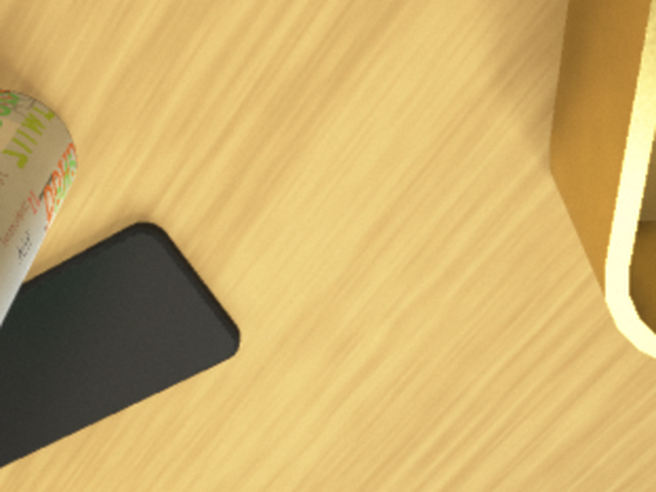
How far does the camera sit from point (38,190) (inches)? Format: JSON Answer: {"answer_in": 13}
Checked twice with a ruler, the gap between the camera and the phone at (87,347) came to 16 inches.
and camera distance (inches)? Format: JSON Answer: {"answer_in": 16}
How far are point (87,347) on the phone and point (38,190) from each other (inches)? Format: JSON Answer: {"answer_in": 4.1}
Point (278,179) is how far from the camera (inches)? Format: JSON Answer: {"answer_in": 14.8}
